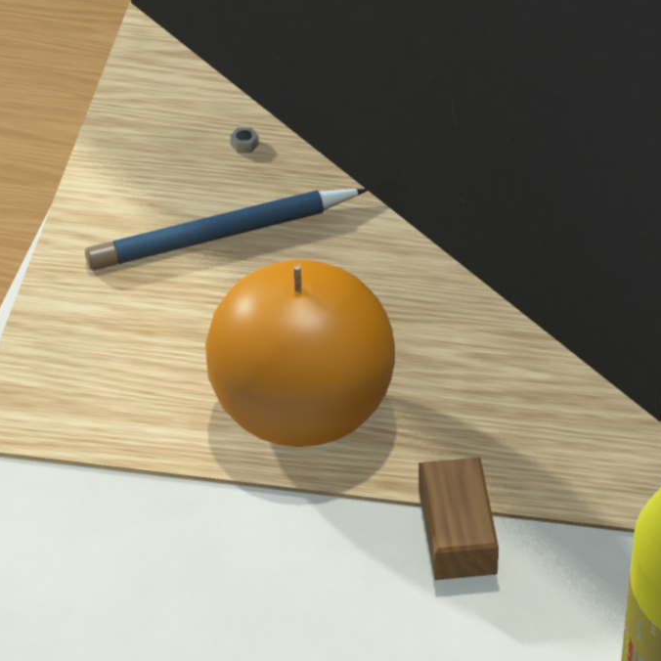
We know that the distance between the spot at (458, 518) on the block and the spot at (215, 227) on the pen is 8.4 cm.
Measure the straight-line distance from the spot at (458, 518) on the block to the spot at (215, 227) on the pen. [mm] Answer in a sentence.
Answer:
As the crow flies, the spot at (458, 518) on the block to the spot at (215, 227) on the pen is 84 millimetres.
